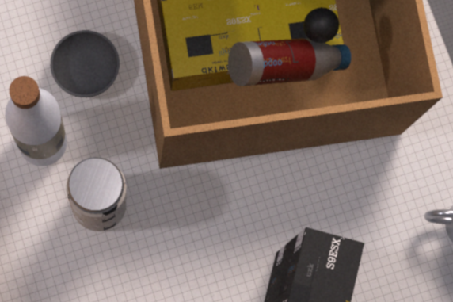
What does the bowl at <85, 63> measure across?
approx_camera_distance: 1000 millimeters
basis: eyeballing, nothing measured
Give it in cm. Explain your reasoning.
Distance ≈ 125.7 cm
Edges: (50, 63), (119, 63)
Span in the image = 119 - 50 = 69 px
Focal length ≈ 1030 px
True span = distance · span in the image / focal length = 125.7 · 69 / 1030 = 8.4 cm
